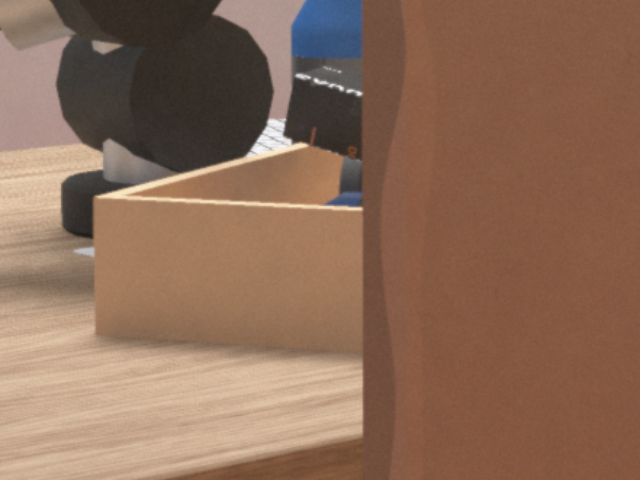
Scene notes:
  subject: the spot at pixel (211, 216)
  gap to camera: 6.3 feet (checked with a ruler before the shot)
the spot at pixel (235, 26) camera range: 7.8 feet
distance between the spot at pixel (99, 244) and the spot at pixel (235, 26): 1.5 feet
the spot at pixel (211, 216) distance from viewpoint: 6.3 feet
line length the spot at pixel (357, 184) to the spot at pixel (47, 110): 13.7 feet
